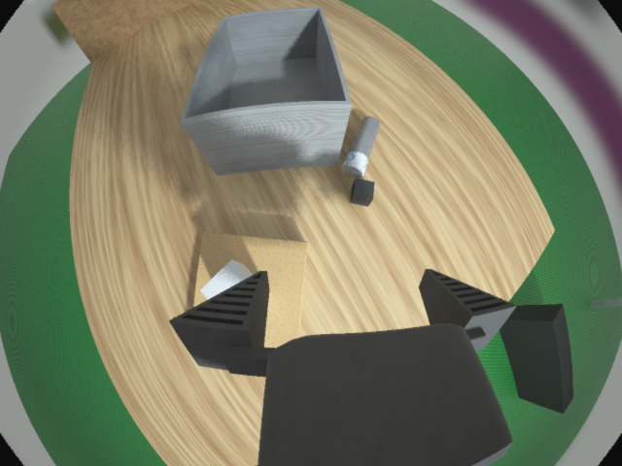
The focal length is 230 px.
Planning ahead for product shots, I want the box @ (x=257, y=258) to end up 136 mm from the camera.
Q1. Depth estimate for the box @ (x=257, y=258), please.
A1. 177 mm, roughly.

